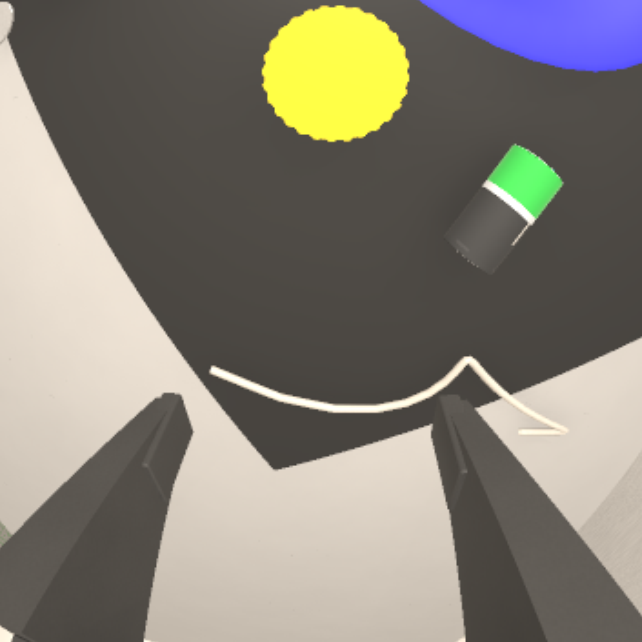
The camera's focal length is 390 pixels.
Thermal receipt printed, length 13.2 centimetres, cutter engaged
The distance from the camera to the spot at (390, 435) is 22.6 centimetres.
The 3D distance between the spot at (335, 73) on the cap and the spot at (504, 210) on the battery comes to 7.9 centimetres.
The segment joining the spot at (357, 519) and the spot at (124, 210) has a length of 26.6 centimetres.
